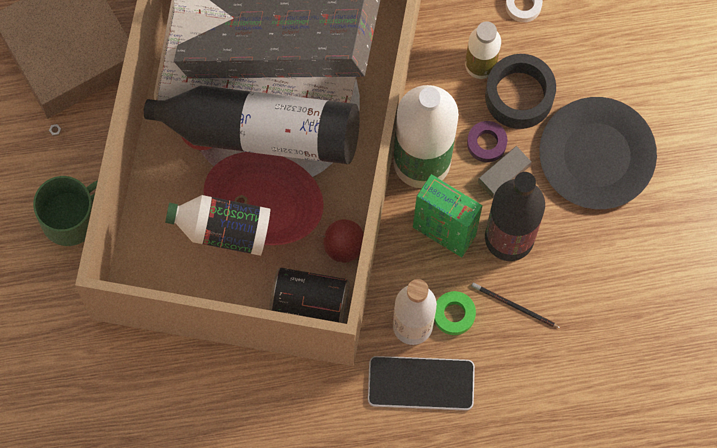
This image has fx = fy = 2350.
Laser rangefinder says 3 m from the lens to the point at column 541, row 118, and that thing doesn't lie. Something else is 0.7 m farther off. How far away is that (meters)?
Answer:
That comes to 3.7 m.
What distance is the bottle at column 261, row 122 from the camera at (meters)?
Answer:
2.82 m from the camera.
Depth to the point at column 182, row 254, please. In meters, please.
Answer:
Depth: 2.96 m.
